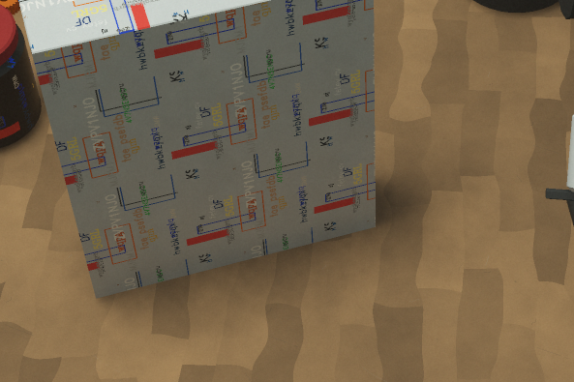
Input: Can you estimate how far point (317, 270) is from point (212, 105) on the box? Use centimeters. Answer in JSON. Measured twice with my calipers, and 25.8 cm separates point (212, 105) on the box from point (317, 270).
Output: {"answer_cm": 25.8}
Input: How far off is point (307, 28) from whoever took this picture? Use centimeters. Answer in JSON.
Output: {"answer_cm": 133.6}
